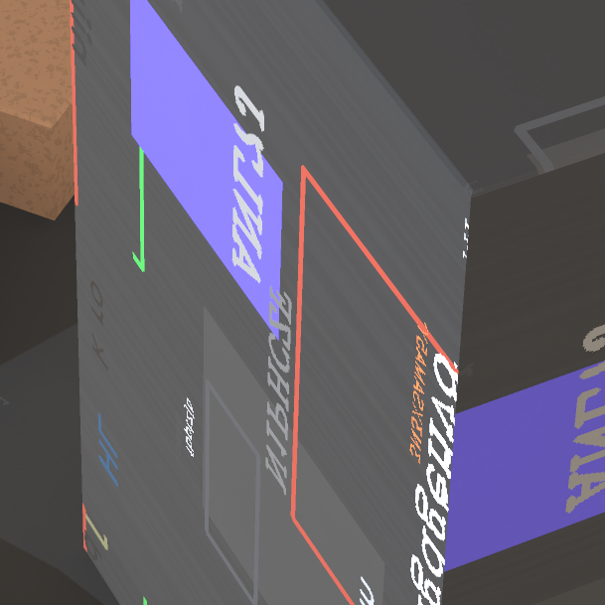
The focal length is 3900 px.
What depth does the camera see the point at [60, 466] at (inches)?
33.8 inches
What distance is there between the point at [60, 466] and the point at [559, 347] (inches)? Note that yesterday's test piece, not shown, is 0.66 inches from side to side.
10 inches
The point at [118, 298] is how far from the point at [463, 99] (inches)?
6.8 inches
